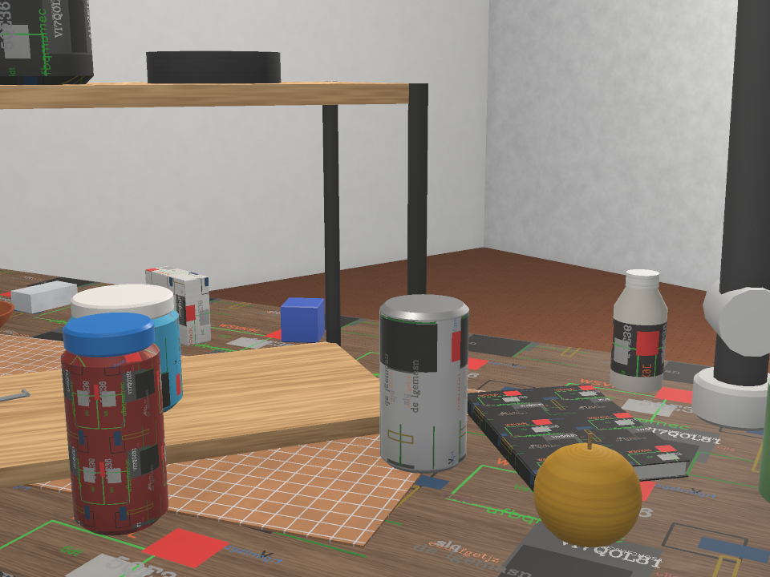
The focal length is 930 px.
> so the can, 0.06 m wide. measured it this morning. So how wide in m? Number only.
0.06
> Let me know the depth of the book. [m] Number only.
0.702
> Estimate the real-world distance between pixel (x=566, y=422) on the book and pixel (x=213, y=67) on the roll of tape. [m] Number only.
0.366
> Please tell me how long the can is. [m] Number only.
0.123
